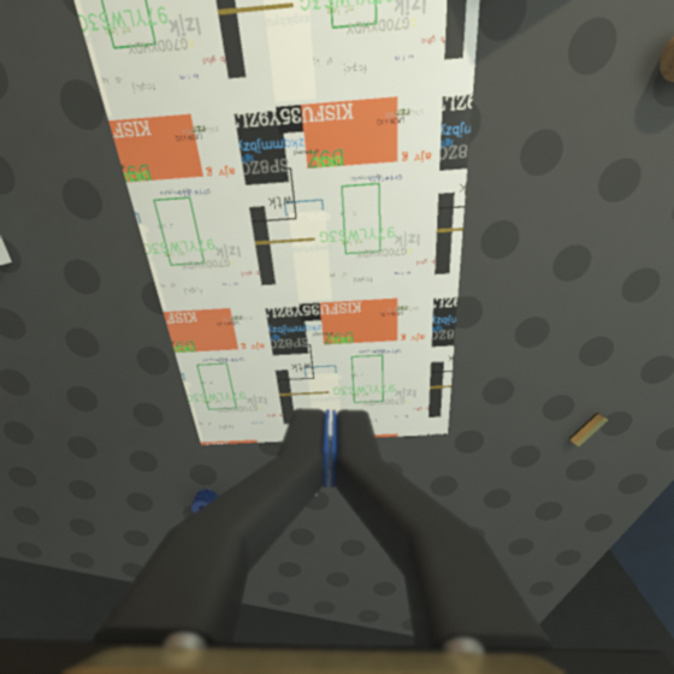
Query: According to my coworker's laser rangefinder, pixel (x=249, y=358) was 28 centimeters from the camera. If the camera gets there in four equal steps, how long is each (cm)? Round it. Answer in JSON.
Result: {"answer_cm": 7}
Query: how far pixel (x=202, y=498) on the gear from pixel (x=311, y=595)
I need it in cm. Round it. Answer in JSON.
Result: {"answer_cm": 19}
